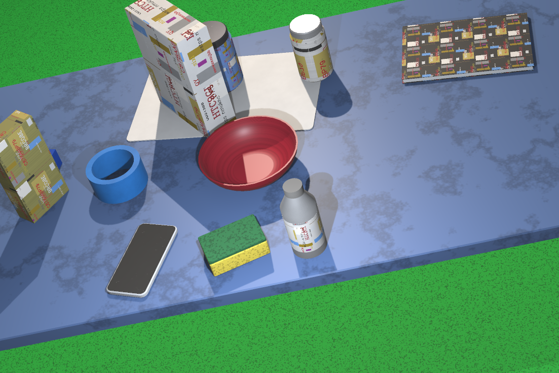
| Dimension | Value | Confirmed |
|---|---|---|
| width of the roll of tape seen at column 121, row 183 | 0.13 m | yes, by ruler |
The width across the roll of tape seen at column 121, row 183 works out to 0.13 m.
